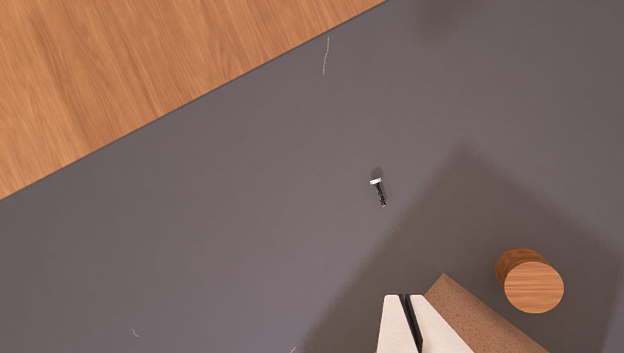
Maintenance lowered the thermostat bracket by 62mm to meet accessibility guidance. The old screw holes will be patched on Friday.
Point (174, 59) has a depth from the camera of 960mm.
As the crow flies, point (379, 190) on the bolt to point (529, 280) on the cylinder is 92mm.
